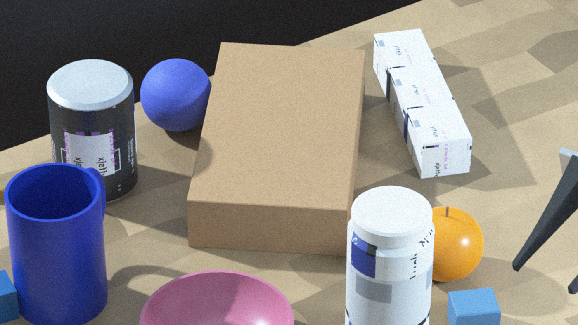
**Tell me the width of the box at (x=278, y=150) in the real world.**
The box at (x=278, y=150) measures 0.14 m across.

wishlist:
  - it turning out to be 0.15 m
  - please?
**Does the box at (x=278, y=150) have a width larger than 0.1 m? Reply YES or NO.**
YES

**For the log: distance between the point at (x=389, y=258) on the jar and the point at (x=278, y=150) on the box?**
The straight-line distance between the point at (x=389, y=258) on the jar and the point at (x=278, y=150) on the box is 0.26 m.

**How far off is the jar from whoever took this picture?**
The distance between the lens and the jar is 1.52 m.

